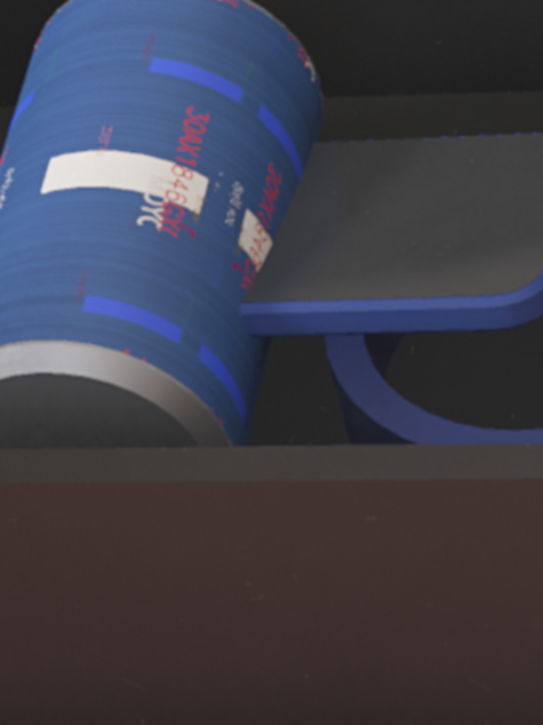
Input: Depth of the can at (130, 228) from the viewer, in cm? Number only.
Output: 86.7
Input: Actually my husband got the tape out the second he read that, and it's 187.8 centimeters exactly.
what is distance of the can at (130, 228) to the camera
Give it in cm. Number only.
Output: 187.8
